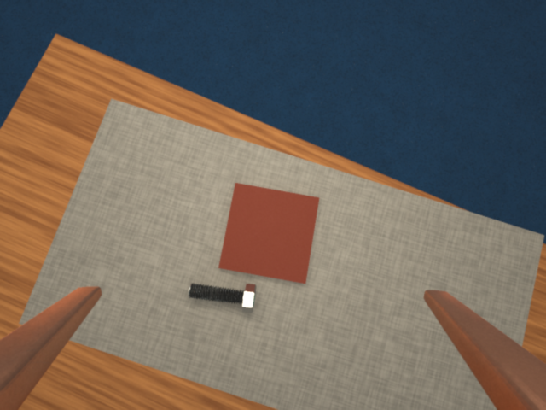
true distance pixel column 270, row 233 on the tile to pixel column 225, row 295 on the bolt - 3.1 in
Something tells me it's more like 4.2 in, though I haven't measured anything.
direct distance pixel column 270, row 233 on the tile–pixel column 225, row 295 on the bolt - 3.1 in
